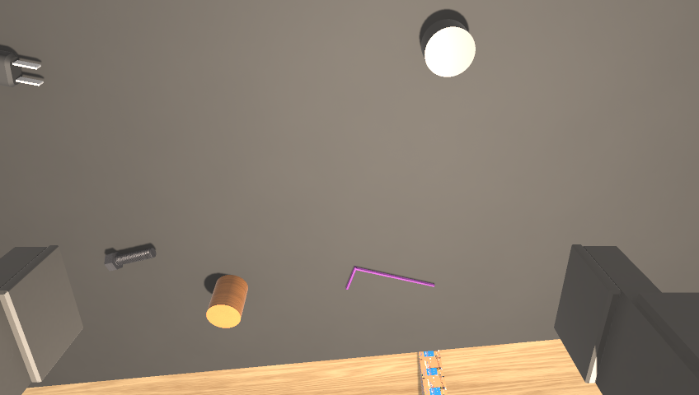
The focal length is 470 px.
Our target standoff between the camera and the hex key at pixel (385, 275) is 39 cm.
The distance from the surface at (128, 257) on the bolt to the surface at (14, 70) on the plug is 18.3 cm.
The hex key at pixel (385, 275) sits 46.9 cm from the camera.
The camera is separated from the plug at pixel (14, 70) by 34.4 cm.
